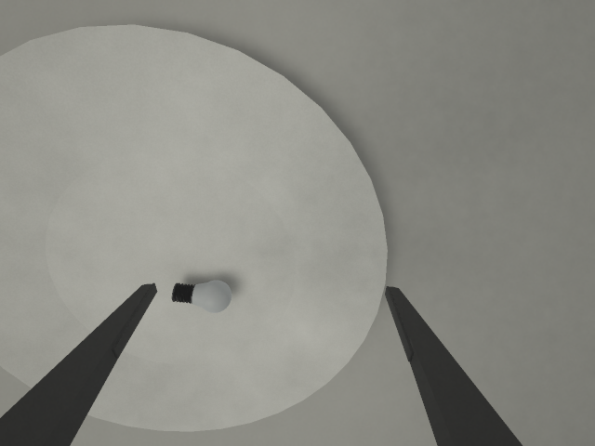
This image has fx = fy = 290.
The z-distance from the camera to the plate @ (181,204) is 172 mm.
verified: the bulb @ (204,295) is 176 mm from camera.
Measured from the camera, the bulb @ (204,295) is 176 mm away.
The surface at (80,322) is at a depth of 198 mm.
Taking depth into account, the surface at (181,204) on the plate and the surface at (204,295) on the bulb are 56 mm apart.
